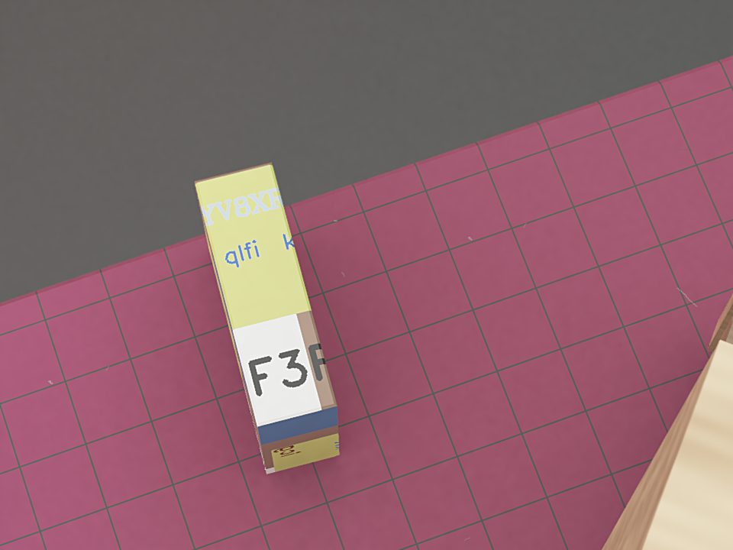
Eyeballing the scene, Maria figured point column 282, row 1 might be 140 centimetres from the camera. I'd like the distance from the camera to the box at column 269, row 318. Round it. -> 69 centimetres
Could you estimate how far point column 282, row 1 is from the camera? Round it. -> 184 centimetres
